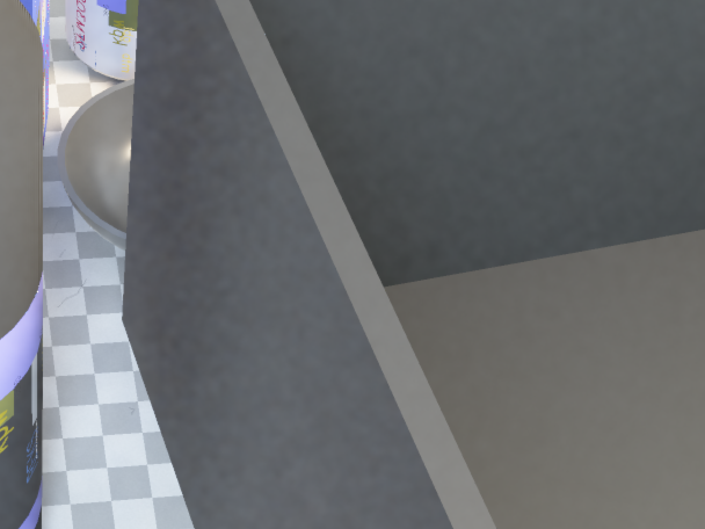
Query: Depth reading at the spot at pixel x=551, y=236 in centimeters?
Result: 77
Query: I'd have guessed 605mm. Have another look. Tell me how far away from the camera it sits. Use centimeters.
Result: 77
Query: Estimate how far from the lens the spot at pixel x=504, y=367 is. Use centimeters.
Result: 73.6
